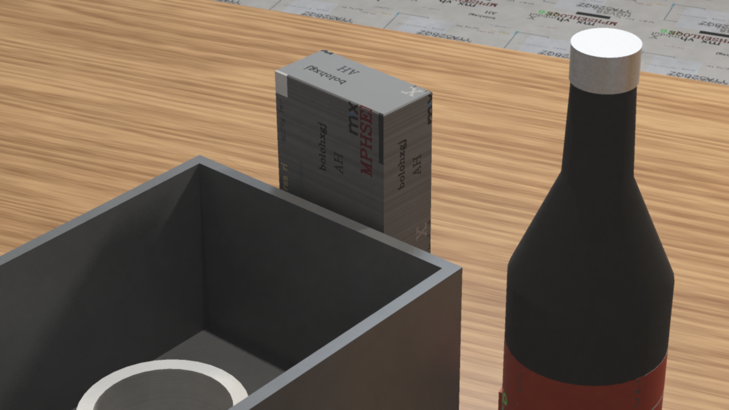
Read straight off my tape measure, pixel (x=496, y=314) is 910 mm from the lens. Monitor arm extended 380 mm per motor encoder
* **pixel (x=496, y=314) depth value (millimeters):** 910
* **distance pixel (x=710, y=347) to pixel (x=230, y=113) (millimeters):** 392
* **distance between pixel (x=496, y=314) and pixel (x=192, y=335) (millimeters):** 166
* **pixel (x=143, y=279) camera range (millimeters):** 844
